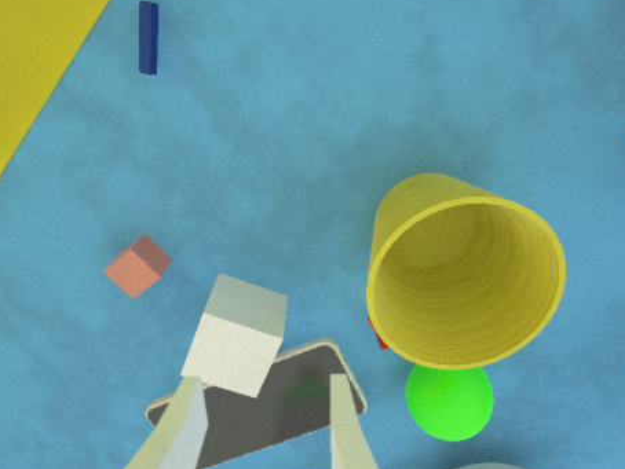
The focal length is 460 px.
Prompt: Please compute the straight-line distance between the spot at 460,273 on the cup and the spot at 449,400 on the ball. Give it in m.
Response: Approx. 0.079 meters

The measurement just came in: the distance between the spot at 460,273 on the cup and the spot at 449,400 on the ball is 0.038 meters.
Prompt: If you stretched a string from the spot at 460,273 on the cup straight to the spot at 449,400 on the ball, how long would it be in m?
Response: 0.038 meters

